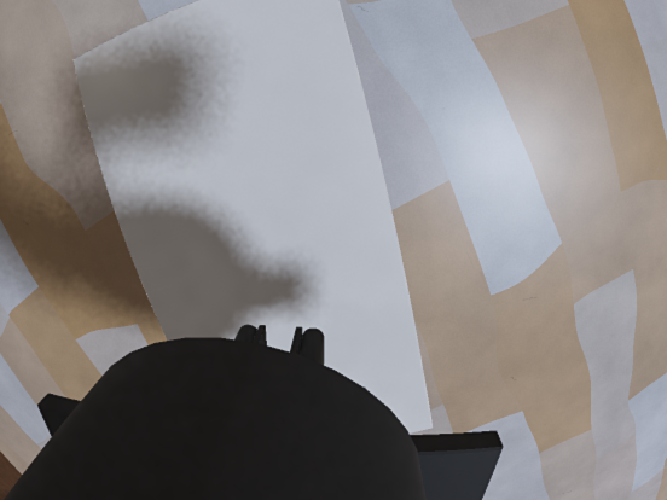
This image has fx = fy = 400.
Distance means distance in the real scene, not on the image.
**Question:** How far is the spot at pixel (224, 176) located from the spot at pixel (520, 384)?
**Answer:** 0.197 m.

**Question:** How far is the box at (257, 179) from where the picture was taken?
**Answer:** 0.145 m.

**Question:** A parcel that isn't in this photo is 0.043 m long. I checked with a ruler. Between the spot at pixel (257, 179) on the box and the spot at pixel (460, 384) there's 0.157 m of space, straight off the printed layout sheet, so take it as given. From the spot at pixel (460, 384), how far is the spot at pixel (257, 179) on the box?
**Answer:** 0.157 m.

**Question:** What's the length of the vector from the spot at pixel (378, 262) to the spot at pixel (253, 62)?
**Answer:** 0.091 m.

